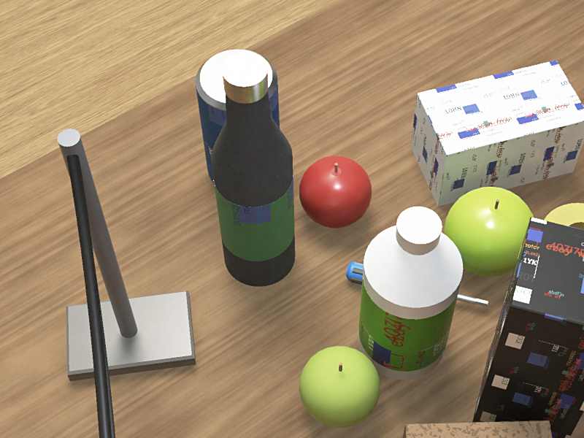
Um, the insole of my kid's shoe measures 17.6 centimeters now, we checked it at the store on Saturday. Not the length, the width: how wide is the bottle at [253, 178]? 5.8 centimeters
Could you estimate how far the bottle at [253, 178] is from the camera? 73.3 centimeters
